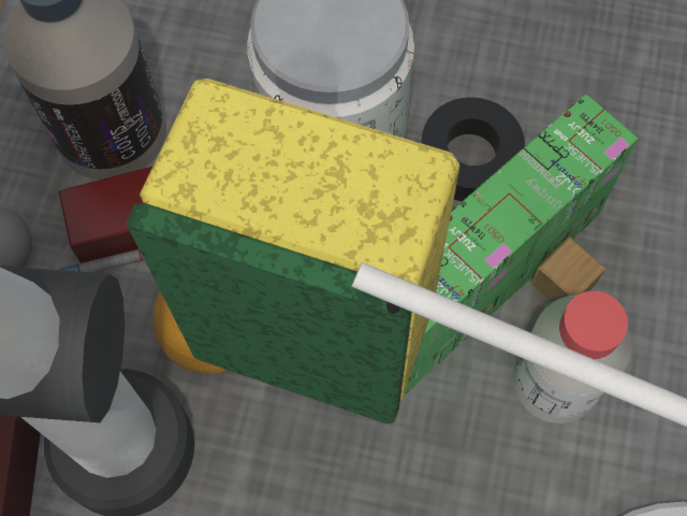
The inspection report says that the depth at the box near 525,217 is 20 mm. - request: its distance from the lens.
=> I think there's been a mix-up: it looks like 509 mm, not 20 mm.
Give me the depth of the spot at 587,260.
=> 573 mm.
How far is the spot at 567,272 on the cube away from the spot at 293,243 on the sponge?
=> 382 mm.
